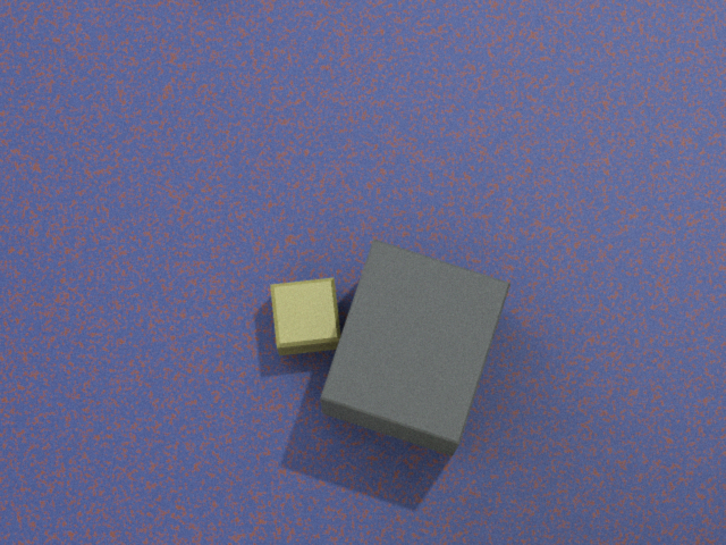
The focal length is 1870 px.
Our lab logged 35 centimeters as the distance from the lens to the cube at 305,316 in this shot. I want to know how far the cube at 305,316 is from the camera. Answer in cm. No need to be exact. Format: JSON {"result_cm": 35}
